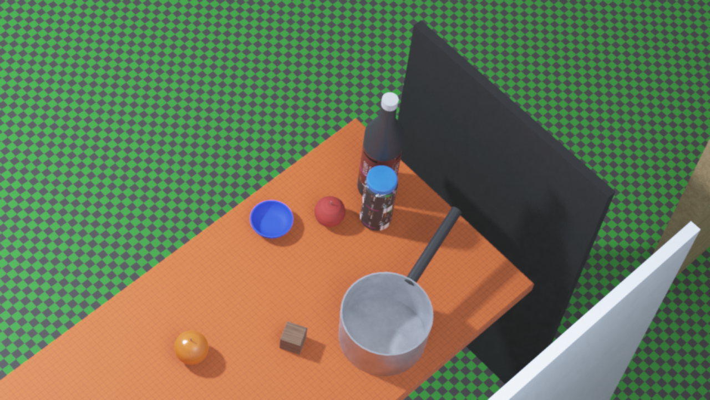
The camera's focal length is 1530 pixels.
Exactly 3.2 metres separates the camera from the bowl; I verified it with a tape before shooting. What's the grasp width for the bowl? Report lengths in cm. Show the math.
Distance from the camera ≈ 320.0 cm, as given
Opposite edges: (250, 219), (292, 219)
Size in pixels = 292 - 250 = 42 px
Actual size = distance from the camera × size in pixels / focal length = 320.0 × 42 / 1530 = 8.8 cm
